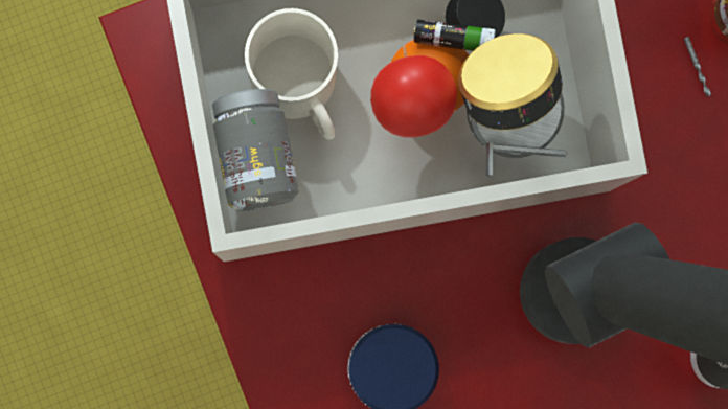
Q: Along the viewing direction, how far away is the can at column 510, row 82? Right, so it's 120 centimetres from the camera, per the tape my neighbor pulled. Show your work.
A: Depth = 120.0 cm, as given
There's nothing to calculate: the depth is 120.0 cm.
